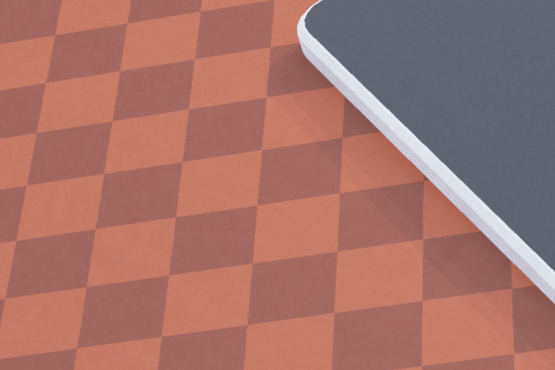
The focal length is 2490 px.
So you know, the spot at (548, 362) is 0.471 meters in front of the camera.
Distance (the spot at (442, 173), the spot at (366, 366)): 0.048 meters
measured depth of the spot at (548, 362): 0.471 meters
